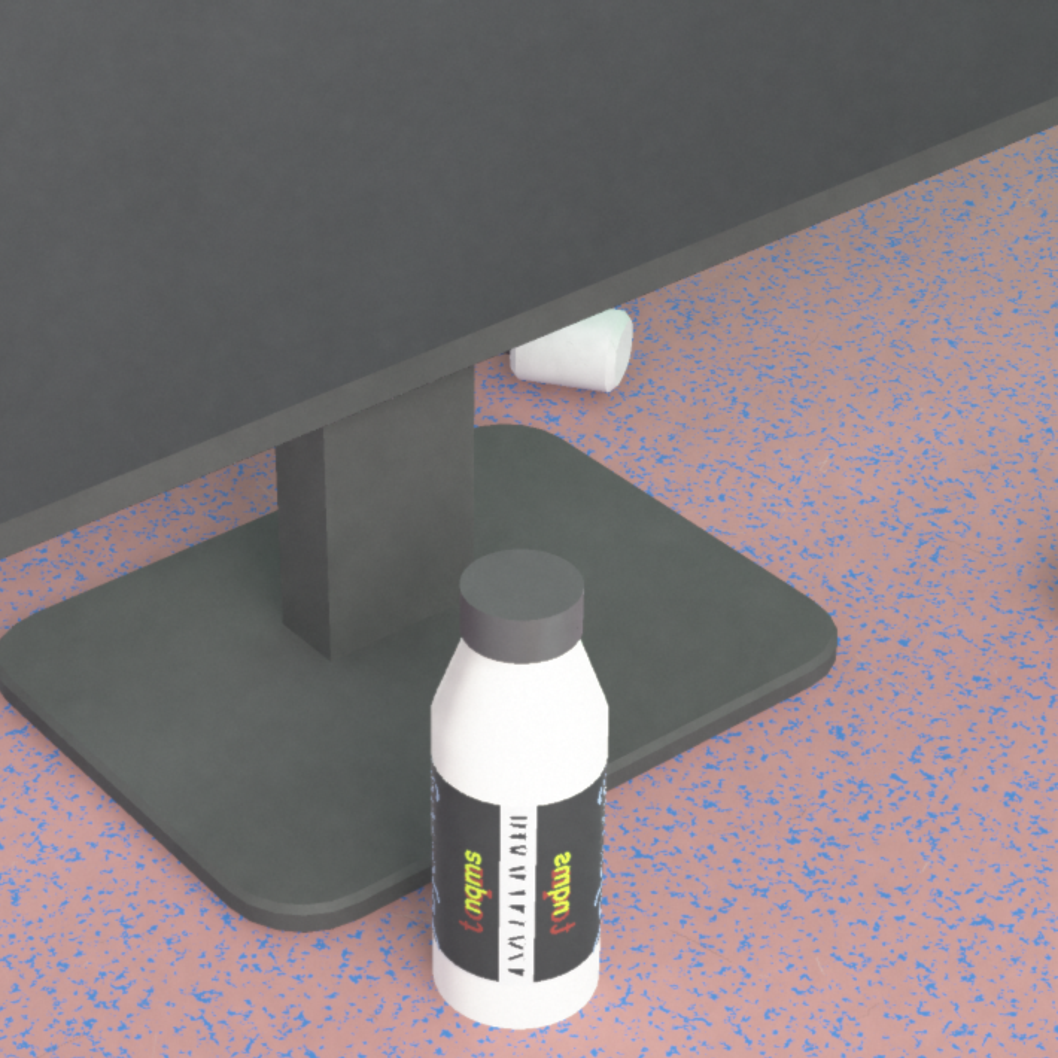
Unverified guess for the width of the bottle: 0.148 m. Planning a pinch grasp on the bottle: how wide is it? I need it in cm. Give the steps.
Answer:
Depth ≈ 70.9 cm
Edge pixels: (432, 789), (605, 789)
Apparent span = 605 - 432 = 173 px
Focal length ≈ 2840 px
Real span = depth * apparent span / focal length = 70.9 * 173 / 2840 = 4.3 cm
